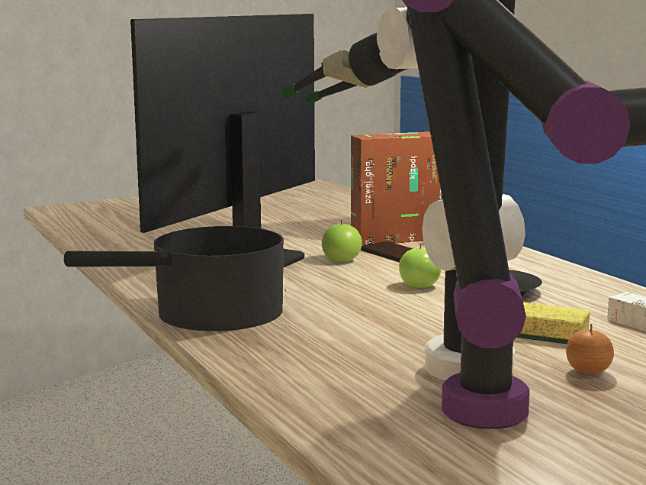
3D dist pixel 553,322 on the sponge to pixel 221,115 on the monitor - 68.6 centimeters
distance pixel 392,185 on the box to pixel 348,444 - 94.6 centimeters
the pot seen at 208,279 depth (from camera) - 147.4 centimeters
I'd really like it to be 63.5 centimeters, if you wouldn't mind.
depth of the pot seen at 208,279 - 147.4 centimeters
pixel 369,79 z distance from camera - 154.4 centimeters
